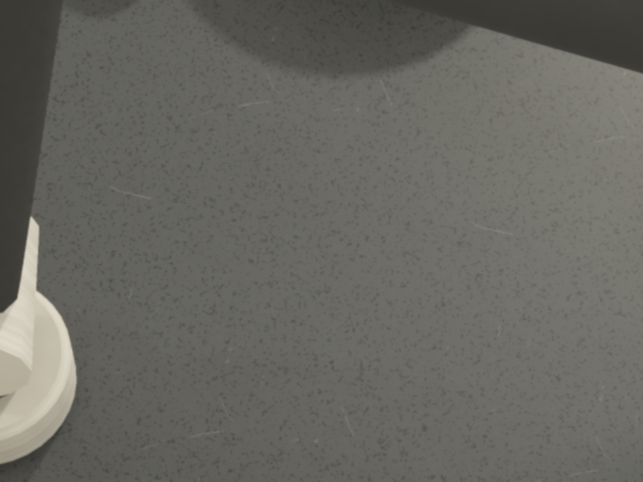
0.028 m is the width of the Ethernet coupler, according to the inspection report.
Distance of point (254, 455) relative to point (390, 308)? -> The segment joining point (390, 308) and point (254, 455) has a length of 0.1 m.
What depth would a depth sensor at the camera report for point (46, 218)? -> Relative to the camera, point (46, 218) sits at a depth of 1.31 m.
